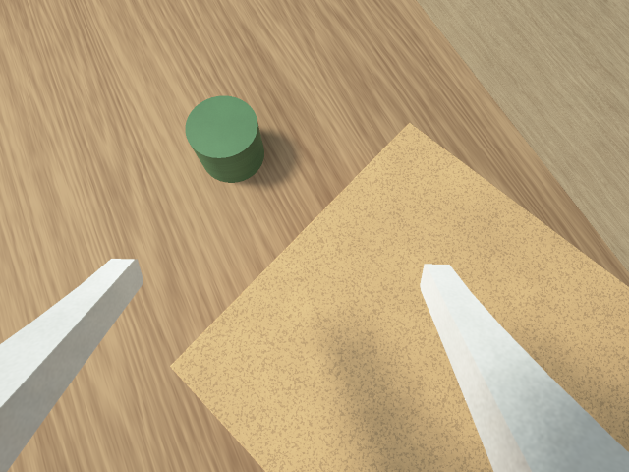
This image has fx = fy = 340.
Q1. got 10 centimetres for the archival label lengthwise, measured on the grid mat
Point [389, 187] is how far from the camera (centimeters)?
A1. Around 21.4 centimetres

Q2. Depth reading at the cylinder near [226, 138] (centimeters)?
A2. Around 24.5 centimetres

